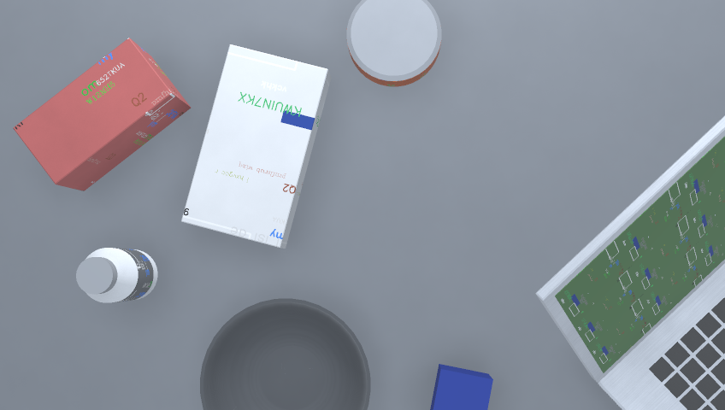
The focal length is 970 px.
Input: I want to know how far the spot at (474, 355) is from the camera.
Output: 0.872 meters
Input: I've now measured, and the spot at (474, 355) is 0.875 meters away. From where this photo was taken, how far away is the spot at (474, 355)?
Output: 0.875 meters
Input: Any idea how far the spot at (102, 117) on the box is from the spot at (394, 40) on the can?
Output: 0.264 meters
